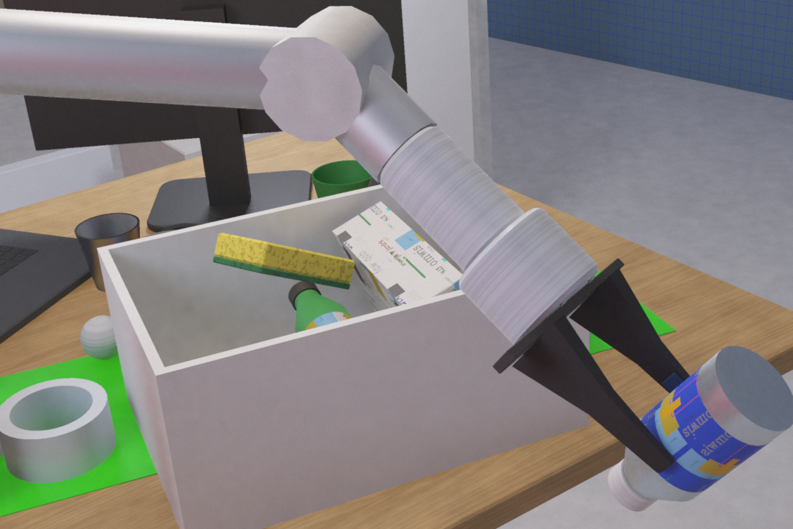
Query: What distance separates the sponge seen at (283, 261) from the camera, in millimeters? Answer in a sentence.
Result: The sponge seen at (283, 261) sits 1031 mm from the camera.
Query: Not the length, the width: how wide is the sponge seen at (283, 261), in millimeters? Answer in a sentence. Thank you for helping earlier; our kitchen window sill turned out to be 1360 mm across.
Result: The span of the sponge seen at (283, 261) from edge to edge is 28 mm.
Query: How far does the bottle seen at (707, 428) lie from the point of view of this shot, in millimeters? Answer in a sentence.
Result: Relative to the camera, the bottle seen at (707, 428) sits at a depth of 603 mm.
